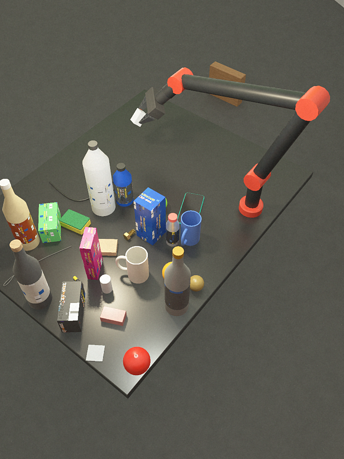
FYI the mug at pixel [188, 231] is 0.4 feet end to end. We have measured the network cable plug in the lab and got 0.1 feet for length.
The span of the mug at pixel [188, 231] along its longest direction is 0.4 feet.
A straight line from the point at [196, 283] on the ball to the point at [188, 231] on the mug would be 0.6 feet long.
